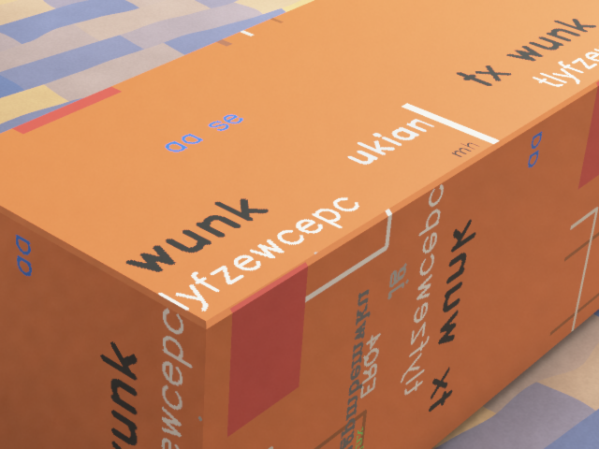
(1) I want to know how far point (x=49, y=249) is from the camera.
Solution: Roughly 24 cm.
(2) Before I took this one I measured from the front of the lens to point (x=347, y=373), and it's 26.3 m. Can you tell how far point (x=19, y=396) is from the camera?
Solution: Estimated at 26.5 cm.
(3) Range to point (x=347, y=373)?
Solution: About 26.3 cm, going by the photo. Is 26.3 m a typo?
